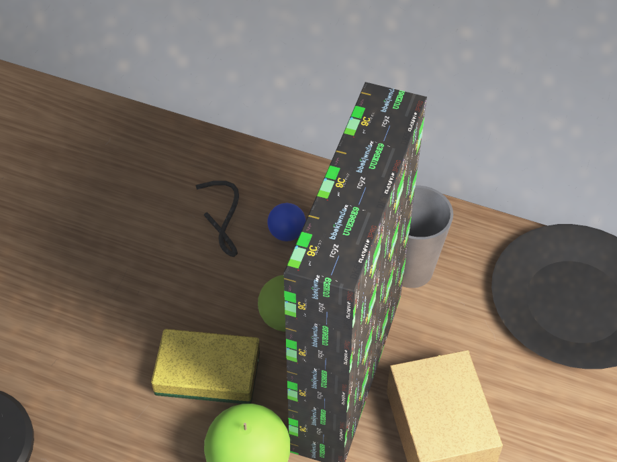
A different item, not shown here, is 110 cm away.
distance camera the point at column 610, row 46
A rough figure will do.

223 cm

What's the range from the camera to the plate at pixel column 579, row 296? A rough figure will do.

110 cm

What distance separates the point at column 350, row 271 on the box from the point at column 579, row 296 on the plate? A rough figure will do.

44 cm

